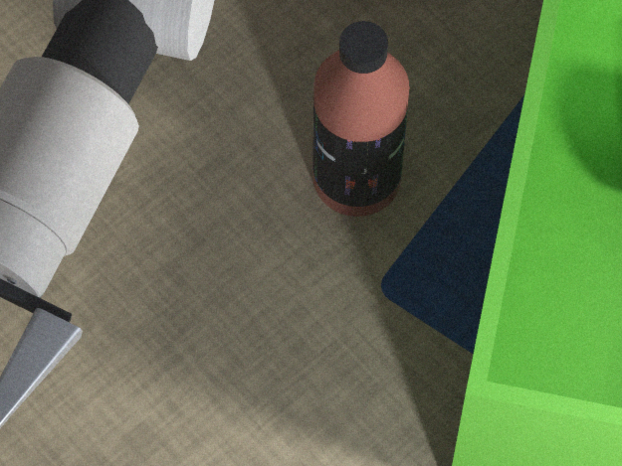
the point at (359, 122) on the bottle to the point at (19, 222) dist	35.1 centimetres
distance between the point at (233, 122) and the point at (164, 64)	6.8 centimetres
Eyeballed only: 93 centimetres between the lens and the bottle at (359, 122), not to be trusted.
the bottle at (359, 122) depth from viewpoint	133.9 centimetres
